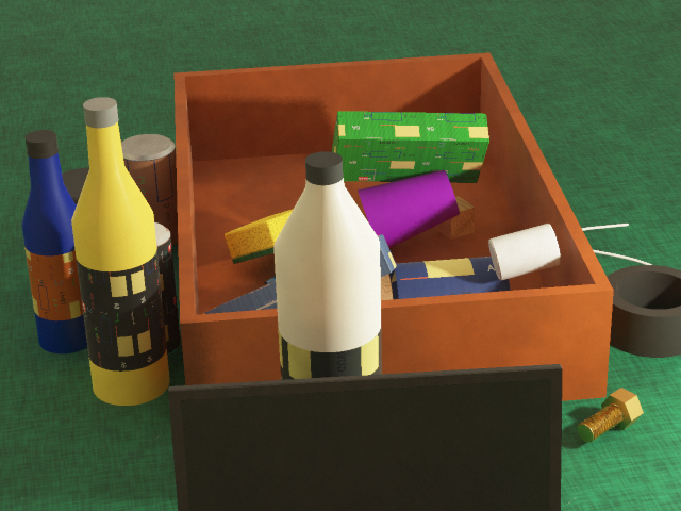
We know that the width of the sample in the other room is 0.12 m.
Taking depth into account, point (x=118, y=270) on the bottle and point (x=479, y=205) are 0.559 m apart.
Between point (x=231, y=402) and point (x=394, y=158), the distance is 0.592 m.
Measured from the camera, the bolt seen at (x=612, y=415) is 1.394 m away.
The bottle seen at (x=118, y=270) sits 1.394 m from the camera.
